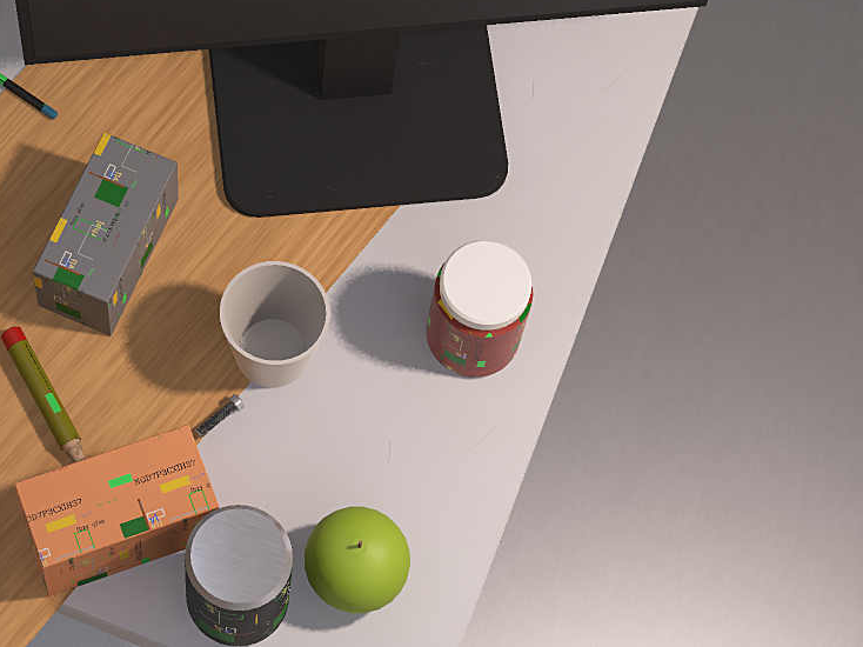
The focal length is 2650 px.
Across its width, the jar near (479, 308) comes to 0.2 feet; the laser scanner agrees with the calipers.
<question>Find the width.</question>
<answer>0.2 feet.</answer>
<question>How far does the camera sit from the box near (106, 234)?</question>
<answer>5.7 feet.</answer>
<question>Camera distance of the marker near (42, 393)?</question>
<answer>5.7 feet.</answer>
